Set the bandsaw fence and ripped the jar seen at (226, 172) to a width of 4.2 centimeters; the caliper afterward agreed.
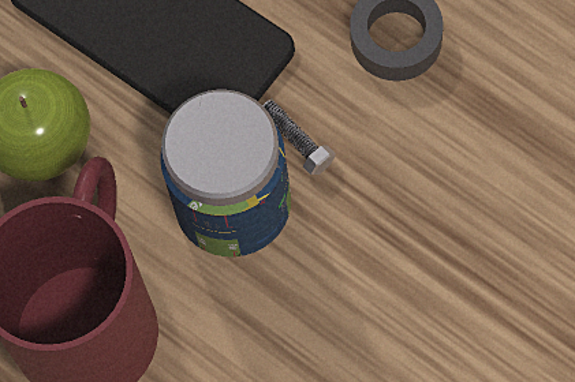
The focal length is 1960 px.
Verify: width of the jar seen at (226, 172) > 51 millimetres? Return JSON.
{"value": false}
